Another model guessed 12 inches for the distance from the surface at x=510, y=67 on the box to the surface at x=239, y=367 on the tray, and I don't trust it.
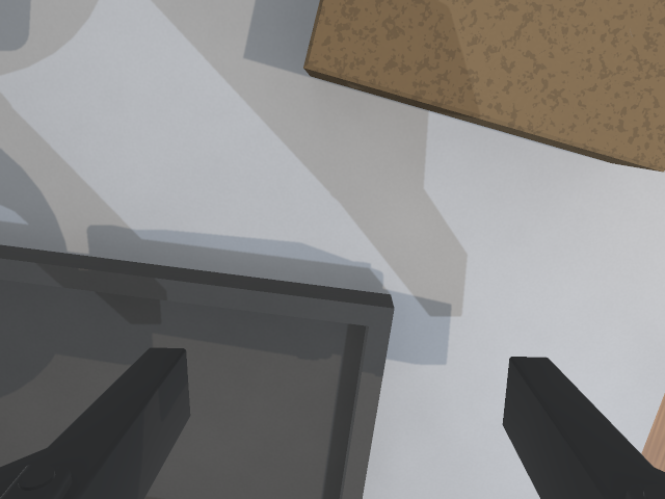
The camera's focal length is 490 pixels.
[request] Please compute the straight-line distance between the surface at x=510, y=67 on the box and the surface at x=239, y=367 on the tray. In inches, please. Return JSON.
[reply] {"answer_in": 4.1}
